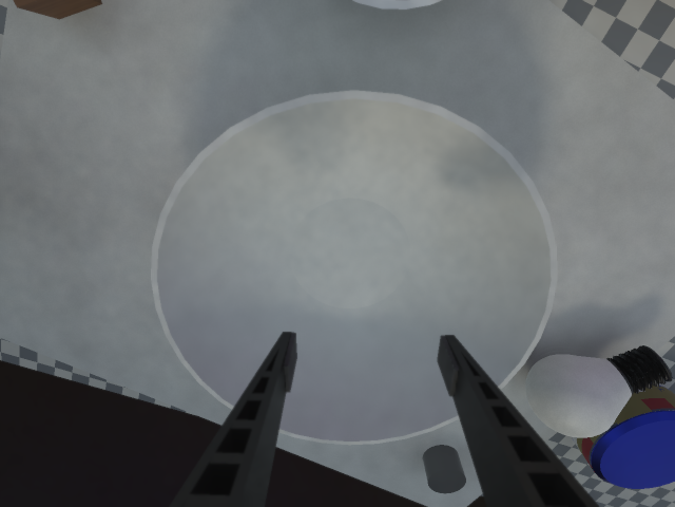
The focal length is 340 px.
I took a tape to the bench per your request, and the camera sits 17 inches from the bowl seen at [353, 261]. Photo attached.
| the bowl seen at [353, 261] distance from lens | 17 inches |
